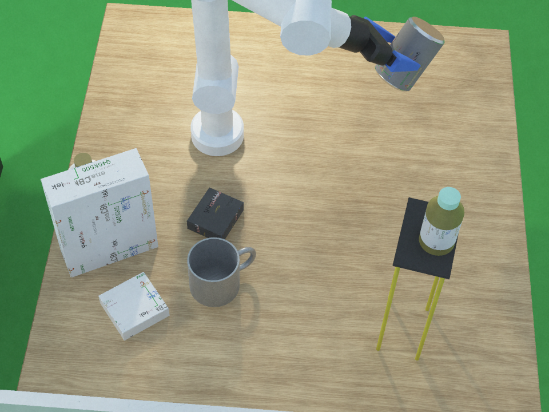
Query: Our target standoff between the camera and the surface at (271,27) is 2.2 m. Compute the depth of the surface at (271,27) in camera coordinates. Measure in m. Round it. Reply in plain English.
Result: The depth is 2.1 m.
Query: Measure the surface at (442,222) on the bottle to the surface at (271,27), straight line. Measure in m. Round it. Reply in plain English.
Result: Around 0.9 m.
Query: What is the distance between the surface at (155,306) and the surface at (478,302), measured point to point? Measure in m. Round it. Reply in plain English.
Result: Straight line: 0.6 m.
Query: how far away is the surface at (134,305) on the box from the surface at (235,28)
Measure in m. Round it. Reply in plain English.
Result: It's about 0.7 m.
